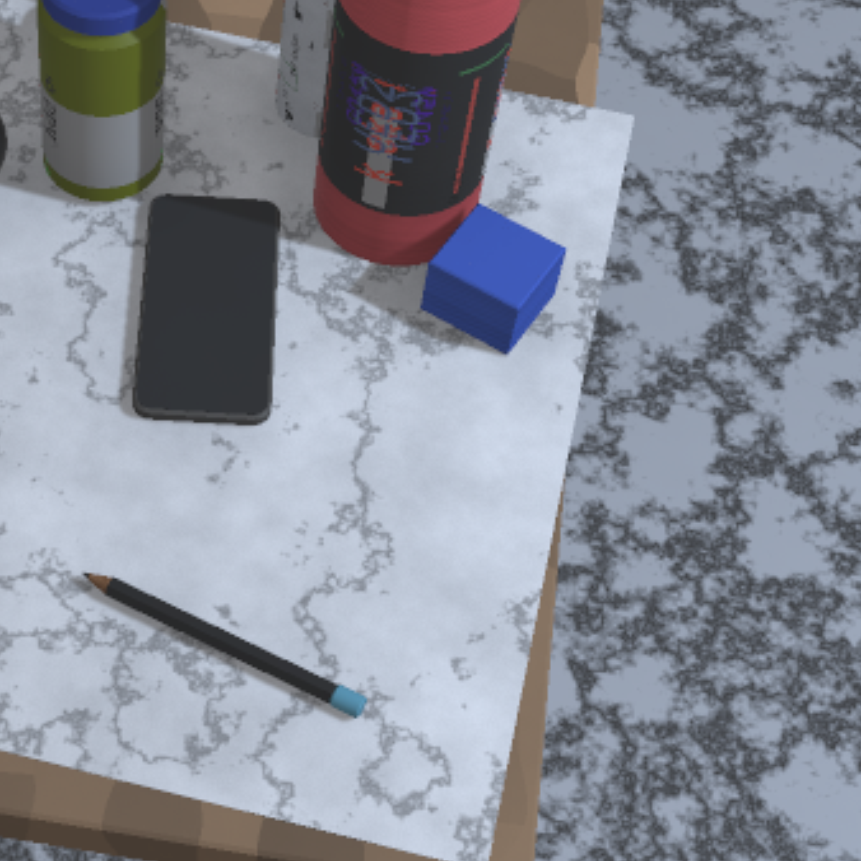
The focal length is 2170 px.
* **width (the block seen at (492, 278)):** 2.3 inches.
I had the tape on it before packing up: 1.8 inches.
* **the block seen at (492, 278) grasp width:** 1.8 inches.
